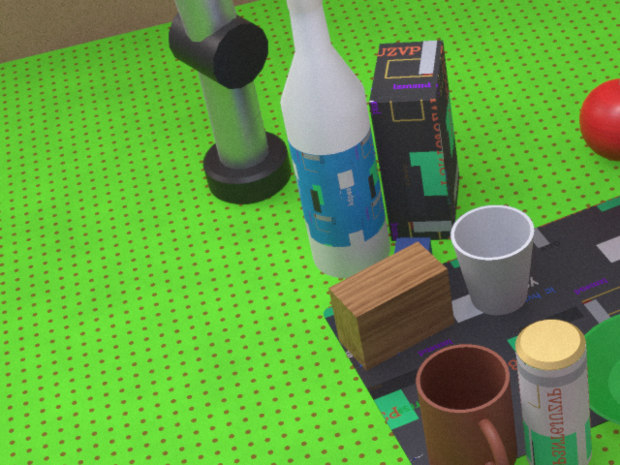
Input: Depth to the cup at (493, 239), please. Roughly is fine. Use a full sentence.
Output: The cup at (493, 239) sits 137 centimetres from the camera.
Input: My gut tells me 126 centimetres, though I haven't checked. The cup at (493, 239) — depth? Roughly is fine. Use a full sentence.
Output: The scene depth at the cup at (493, 239) is 137 centimetres.
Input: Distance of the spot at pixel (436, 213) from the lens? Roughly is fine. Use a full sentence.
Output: The spot at pixel (436, 213) is at a depth of 143 centimetres.
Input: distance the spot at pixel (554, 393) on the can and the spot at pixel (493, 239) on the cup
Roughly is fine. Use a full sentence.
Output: As the crow flies, the spot at pixel (554, 393) on the can to the spot at pixel (493, 239) on the cup is 26 centimetres.
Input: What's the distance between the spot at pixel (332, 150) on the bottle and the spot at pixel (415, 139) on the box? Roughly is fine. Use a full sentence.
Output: The spot at pixel (332, 150) on the bottle and the spot at pixel (415, 139) on the box are 9 centimetres apart.
